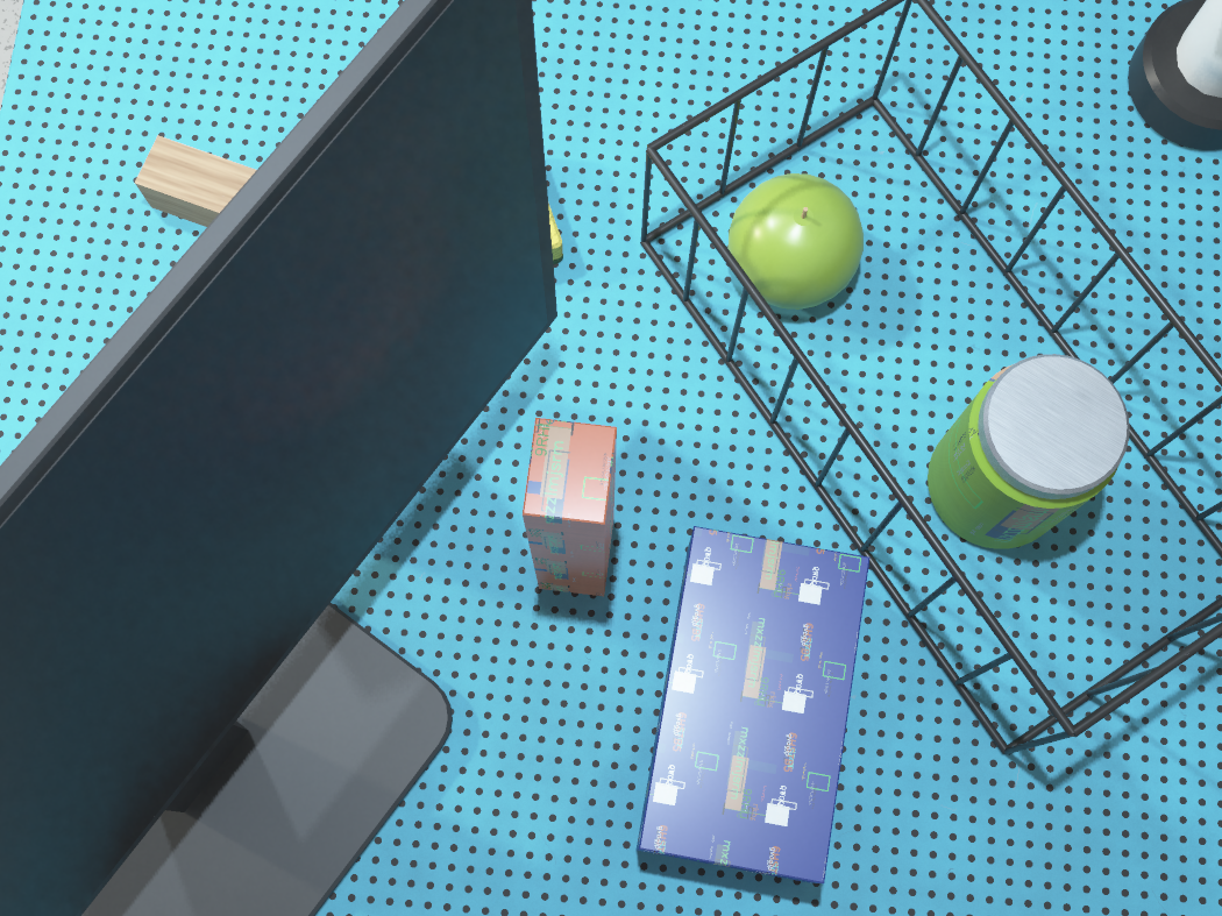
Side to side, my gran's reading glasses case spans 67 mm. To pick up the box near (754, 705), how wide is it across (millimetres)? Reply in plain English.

That'd be about 96 mm.

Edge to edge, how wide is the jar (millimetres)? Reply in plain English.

Something like 75 mm.

